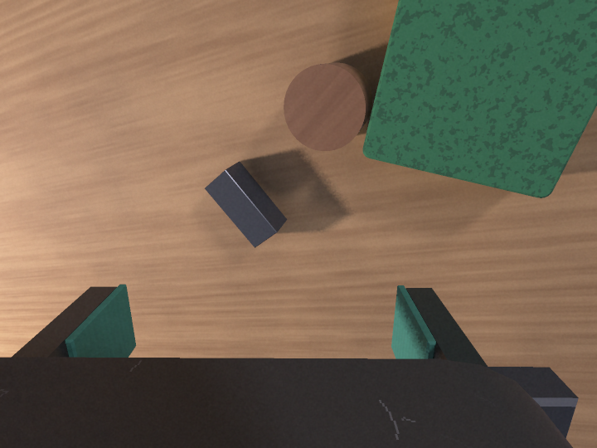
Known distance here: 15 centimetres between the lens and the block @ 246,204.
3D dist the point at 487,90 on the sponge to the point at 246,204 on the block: 9 centimetres
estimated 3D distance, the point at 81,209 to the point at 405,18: 18 centimetres
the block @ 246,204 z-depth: 15 centimetres
